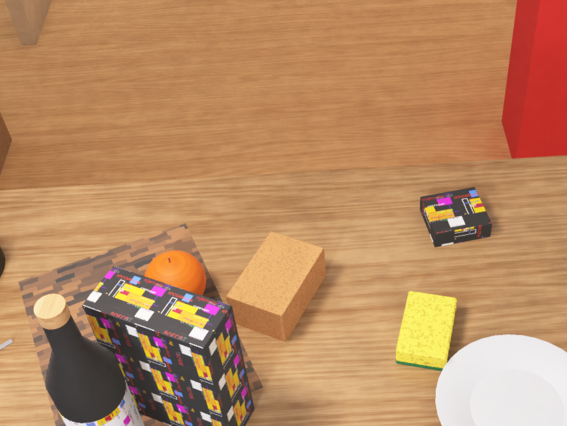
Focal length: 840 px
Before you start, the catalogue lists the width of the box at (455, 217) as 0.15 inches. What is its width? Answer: It looks closer to 3.6 inches, so I'd double-check that 0.15 inches.
